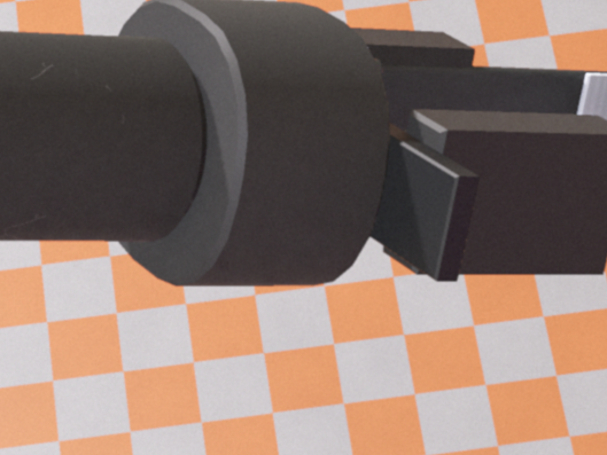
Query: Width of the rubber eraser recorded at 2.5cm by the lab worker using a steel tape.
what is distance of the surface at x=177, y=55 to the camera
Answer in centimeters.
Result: 62.4cm.
